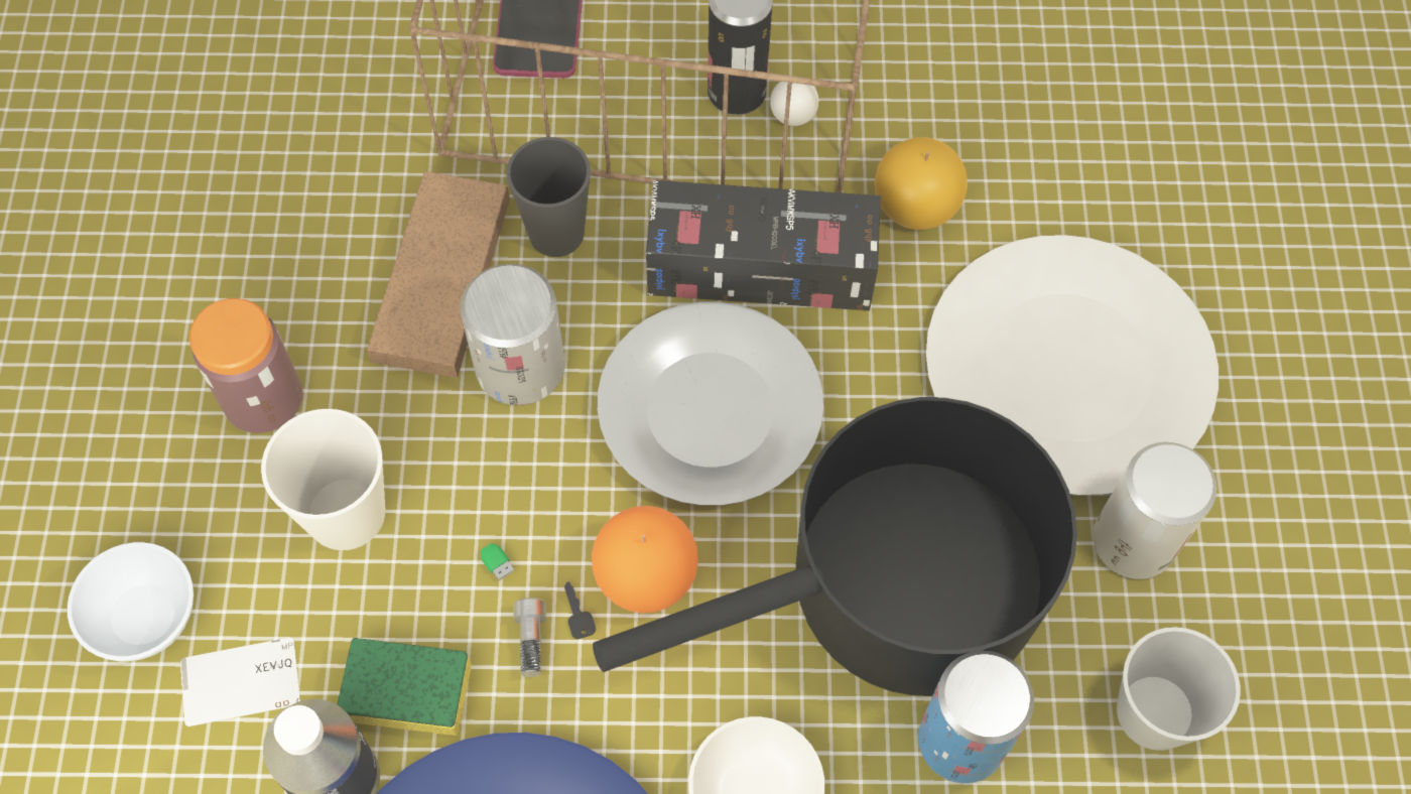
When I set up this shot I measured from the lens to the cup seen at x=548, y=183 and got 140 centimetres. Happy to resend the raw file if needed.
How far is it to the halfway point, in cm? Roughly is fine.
70 centimetres

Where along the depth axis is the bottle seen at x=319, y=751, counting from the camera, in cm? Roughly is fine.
about 111 centimetres

